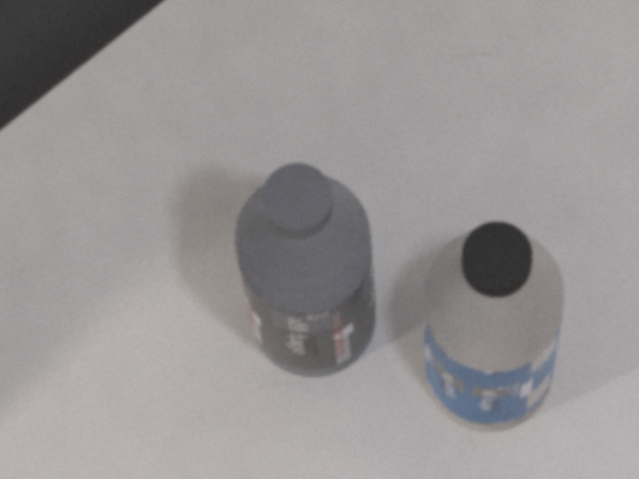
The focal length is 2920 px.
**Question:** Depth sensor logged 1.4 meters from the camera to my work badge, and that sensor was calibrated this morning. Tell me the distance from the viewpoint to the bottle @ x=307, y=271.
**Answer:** Roughly 1.27 meters.

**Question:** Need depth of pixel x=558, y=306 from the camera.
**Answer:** Roughly 1.27 meters.

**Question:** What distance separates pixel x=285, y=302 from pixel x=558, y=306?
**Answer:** Roughly 0.12 meters.

